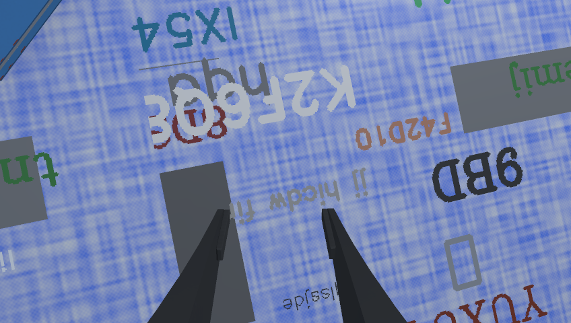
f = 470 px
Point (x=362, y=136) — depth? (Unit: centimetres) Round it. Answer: 20
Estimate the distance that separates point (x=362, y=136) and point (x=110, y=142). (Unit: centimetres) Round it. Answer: 10
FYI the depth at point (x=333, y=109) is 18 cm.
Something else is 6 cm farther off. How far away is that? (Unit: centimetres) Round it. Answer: 24
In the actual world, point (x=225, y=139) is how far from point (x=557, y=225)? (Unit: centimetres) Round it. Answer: 14
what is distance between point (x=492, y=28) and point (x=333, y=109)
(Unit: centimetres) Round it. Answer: 8
